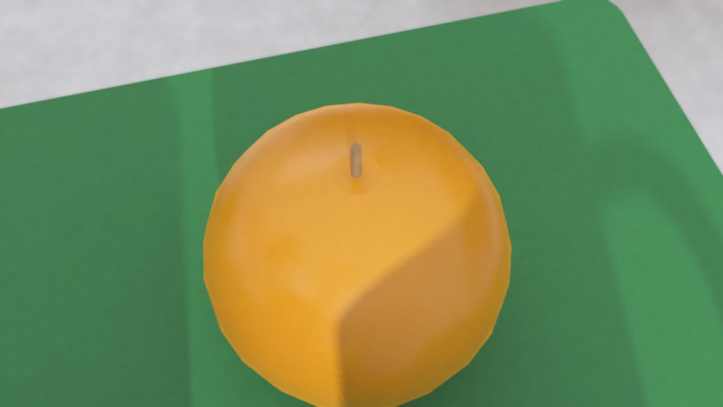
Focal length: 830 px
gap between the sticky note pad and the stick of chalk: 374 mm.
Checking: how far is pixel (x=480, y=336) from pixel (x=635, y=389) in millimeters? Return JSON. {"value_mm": 68}
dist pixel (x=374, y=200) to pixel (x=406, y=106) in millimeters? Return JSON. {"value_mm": 120}
